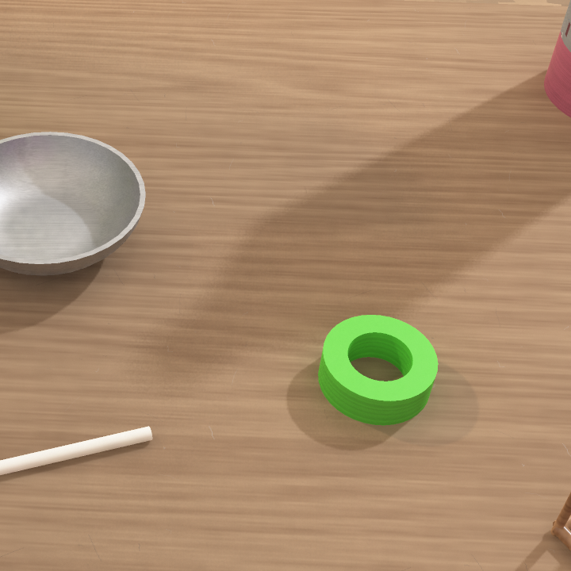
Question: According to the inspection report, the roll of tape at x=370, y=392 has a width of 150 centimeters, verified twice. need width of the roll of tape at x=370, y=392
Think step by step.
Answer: 150 centimeters can't be right, so I'll go by the picture.
Depth: about 53.5 cm
Edge pixels: (322, 353), (432, 386)
Size in pixels = sqrt((432 - 322)^2 + (386 - 353)^2) = 115 px
Focal length: about 1090 px
Real size = depth * size in pixels / focal length = 53.5 * 115 / 1090 = 5.6 cm
